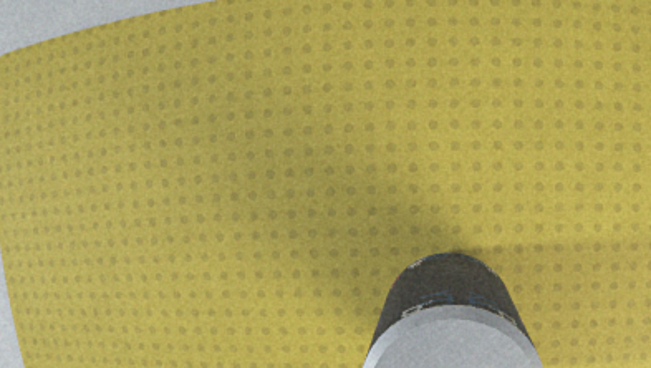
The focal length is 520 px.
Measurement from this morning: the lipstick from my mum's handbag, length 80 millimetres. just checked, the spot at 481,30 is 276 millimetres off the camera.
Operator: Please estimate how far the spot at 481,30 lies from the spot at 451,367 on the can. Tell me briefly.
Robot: It comes to 185 millimetres.
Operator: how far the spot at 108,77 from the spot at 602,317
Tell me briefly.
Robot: It comes to 346 millimetres.
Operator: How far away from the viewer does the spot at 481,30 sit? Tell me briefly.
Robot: The answer is 276 millimetres.
